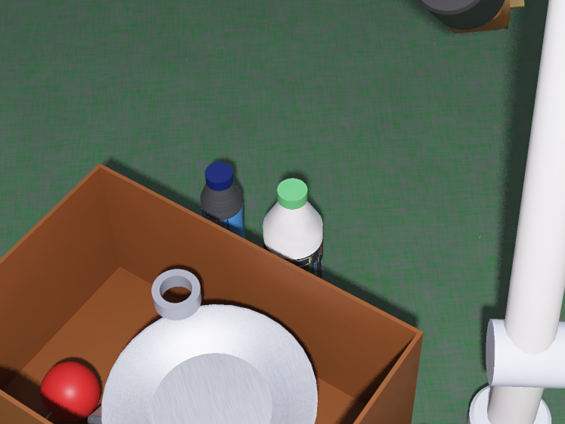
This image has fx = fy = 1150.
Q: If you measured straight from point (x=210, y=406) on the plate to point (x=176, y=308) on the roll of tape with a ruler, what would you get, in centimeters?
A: about 9.8 centimetres
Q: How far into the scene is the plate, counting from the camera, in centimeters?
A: about 108.8 centimetres
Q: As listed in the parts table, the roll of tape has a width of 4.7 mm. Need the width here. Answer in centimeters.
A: That 4.7 mm doesn't fit this picture. I'd estimate 4.7 centimetres.
